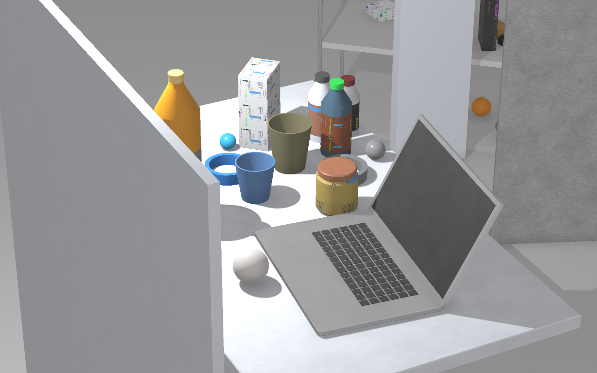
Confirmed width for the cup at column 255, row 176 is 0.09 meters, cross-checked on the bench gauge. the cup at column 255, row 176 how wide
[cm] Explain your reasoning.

True span = 9.0 cm (your figure)
There's nothing to calculate: the width is 9.0 cm.
